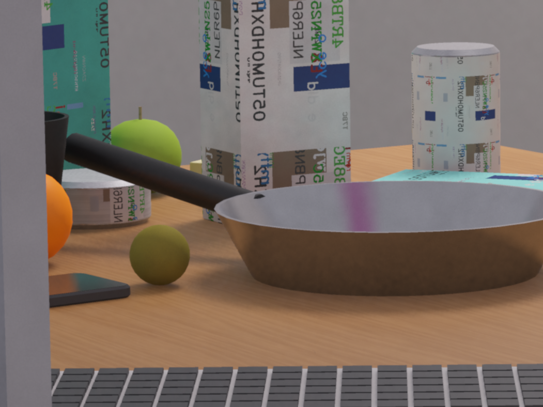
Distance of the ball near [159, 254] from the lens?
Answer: 2.2 metres
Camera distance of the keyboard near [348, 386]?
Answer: 1.79 metres
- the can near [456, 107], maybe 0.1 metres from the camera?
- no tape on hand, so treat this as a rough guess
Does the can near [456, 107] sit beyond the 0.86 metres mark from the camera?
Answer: yes
